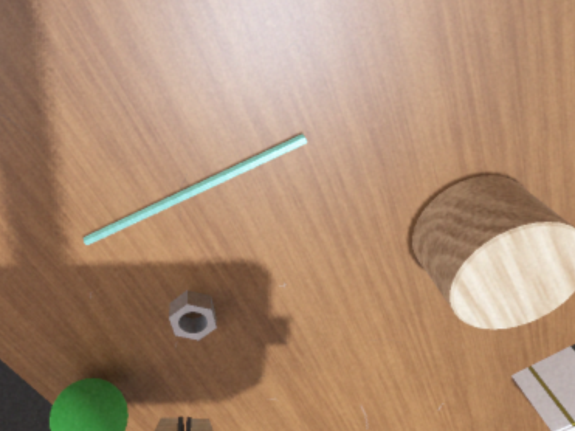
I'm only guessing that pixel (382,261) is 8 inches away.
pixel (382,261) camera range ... 7 inches
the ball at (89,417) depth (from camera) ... 6 inches
